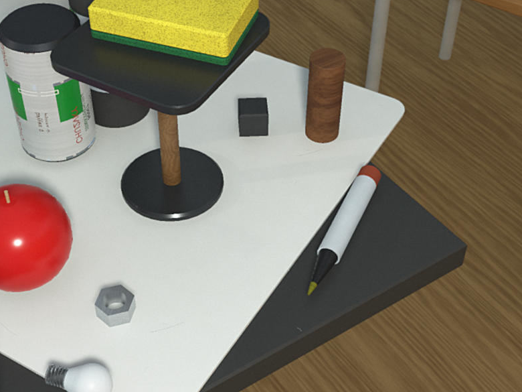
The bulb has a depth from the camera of 597mm.
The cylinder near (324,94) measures 29mm across.
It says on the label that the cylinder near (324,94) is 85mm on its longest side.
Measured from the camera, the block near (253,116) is 793mm away.
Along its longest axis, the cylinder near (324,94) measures 85mm.
